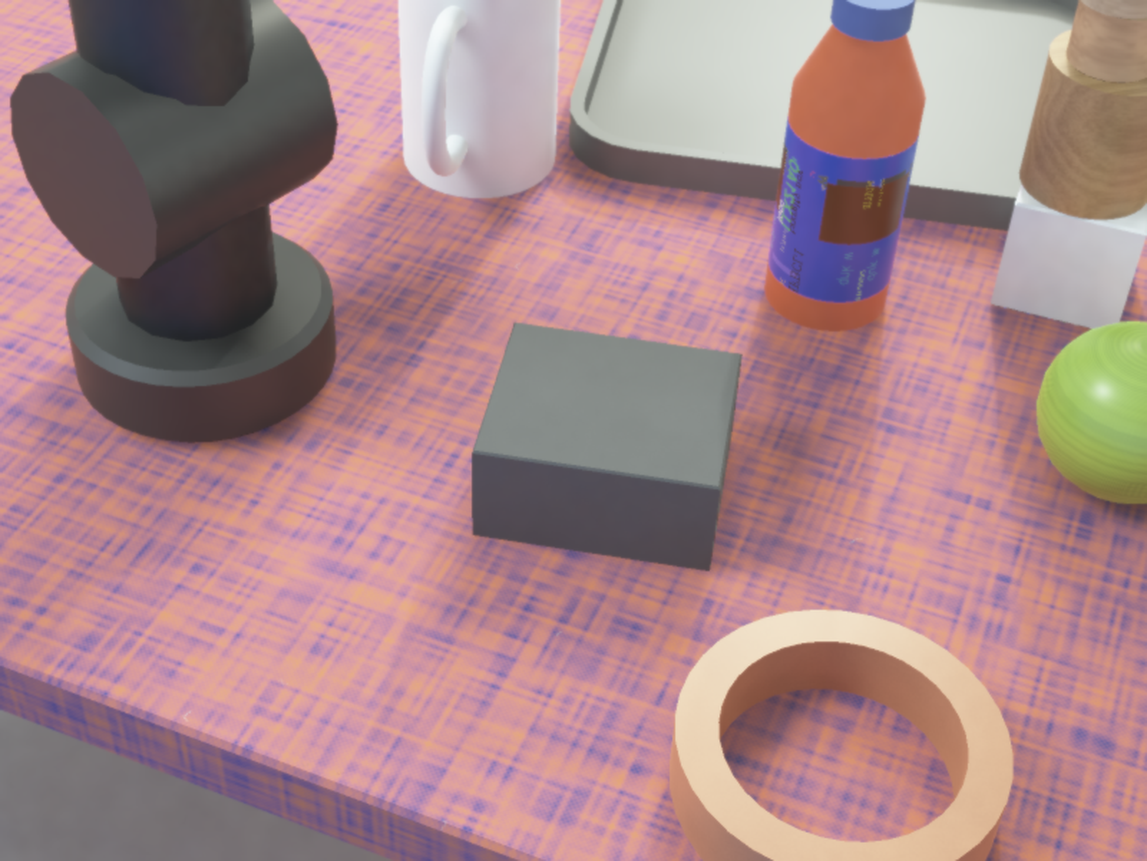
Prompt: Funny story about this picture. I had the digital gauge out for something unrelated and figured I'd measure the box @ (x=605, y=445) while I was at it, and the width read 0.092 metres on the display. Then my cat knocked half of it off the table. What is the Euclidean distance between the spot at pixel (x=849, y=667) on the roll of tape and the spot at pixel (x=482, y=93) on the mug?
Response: 0.332 metres

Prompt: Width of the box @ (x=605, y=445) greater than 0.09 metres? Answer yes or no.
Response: yes

